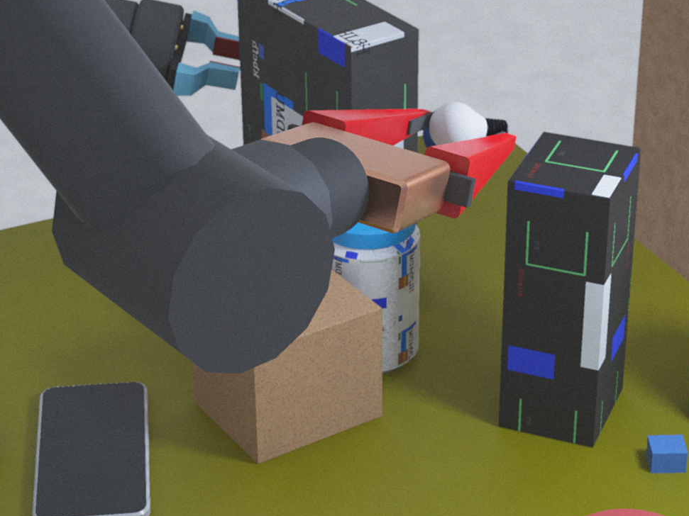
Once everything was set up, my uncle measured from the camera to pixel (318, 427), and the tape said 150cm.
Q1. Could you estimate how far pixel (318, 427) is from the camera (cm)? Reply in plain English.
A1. From what you told me, 150 centimeters.

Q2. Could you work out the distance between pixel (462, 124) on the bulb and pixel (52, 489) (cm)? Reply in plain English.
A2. 45.1 centimeters

